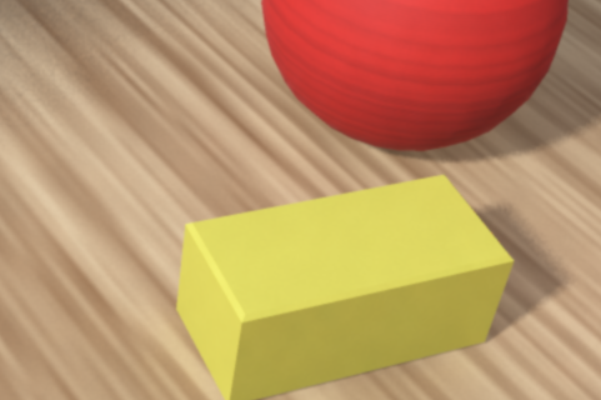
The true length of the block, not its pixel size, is 6 centimetres.
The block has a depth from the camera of 21.4 centimetres.
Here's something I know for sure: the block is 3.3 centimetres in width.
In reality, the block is 3.3 centimetres wide.
